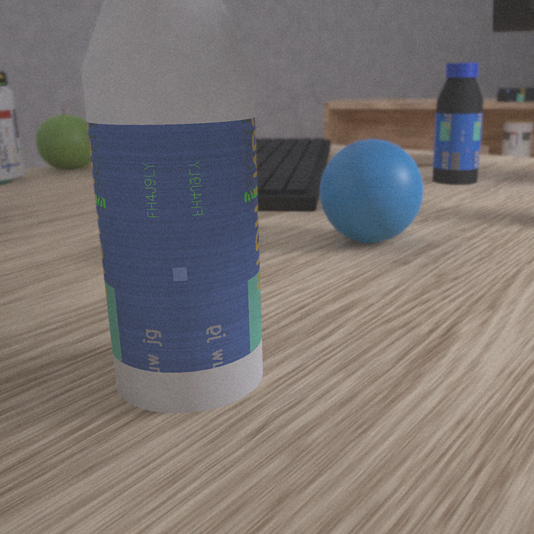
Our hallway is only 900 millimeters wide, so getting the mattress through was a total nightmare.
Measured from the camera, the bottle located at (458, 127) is 590 millimeters away.
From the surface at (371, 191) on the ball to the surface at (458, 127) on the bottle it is 265 millimeters.
